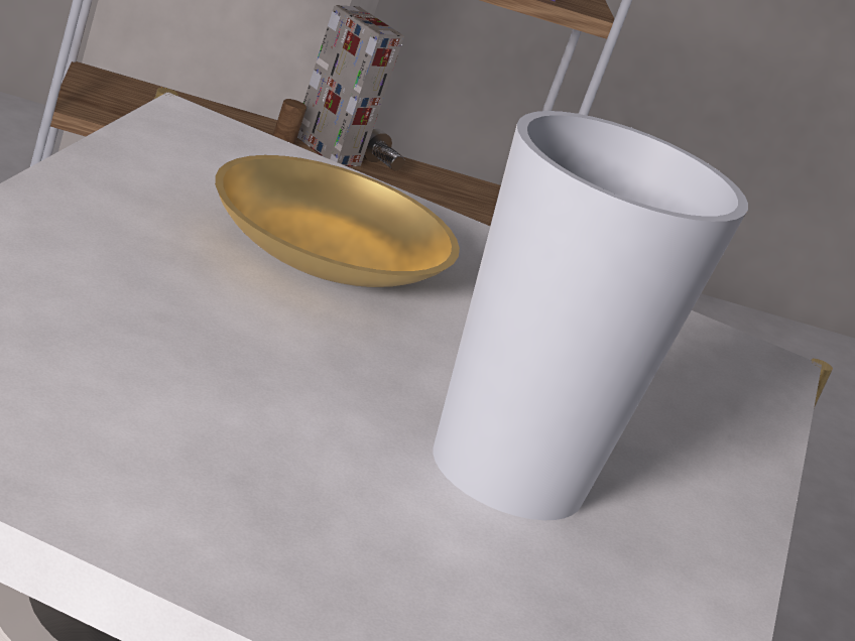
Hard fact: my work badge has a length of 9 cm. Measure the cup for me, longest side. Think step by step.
Depth ~ 53.0 cm
Opposite edges: (454, 484), (650, 135)
Apparent size = sqrt((650 - 454)**2 + (484 - 135)**2) = 400 px
Focal length ~ 1800 px
Physical size = depth * apparent size / focal length = 53.0 * 400 / 1800 = 11.8 cm
